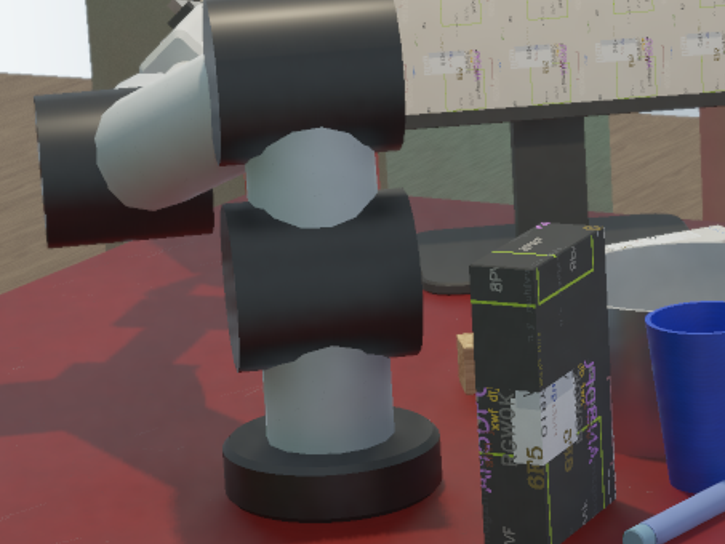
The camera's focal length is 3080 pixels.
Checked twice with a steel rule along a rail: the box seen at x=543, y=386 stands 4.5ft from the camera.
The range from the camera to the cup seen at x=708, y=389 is 4.7ft.
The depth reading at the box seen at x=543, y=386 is 4.5ft.
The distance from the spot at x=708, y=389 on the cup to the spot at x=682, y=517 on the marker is 0.2ft.
